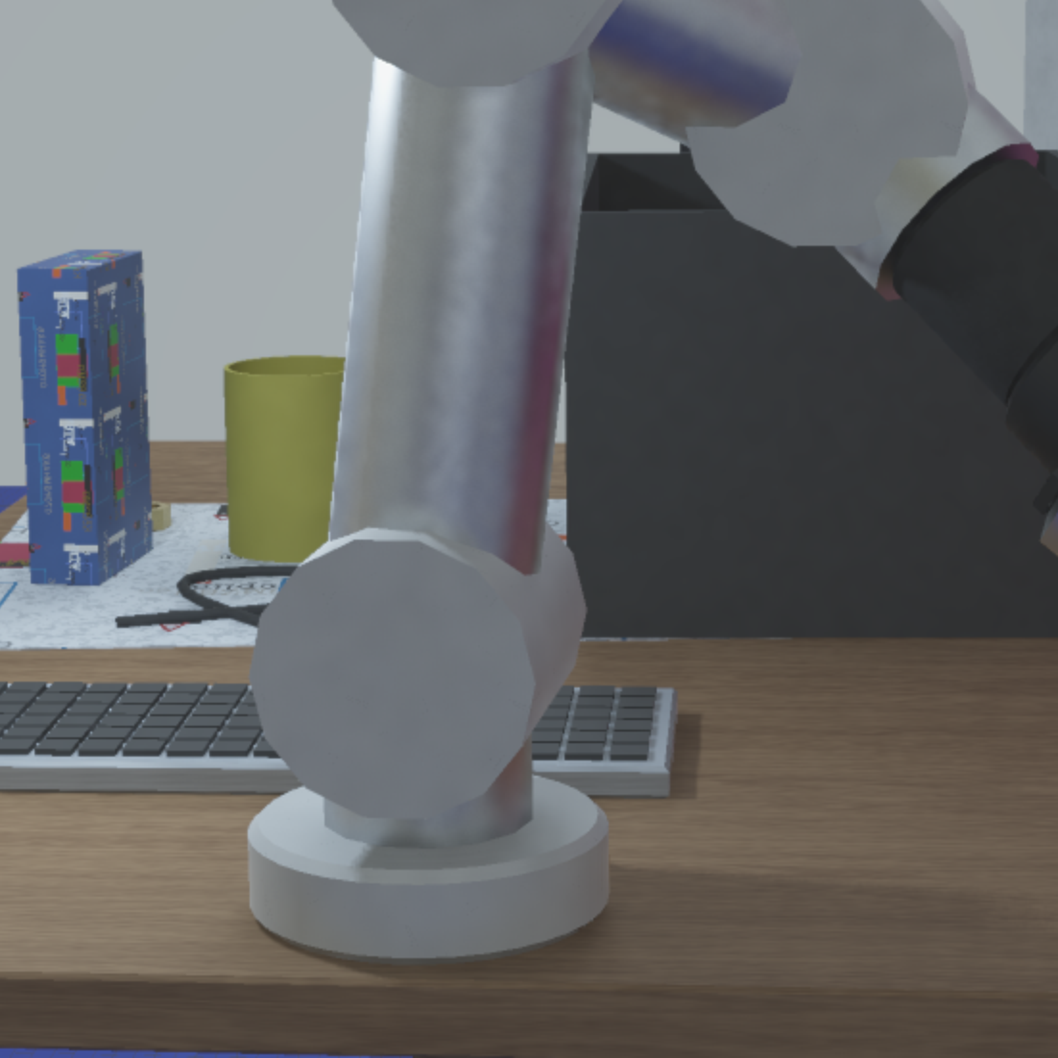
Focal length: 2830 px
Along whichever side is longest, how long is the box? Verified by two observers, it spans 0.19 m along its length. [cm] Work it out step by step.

Real size ≈ 19.0 cm (as stated)
So the length is 19.0 cm.
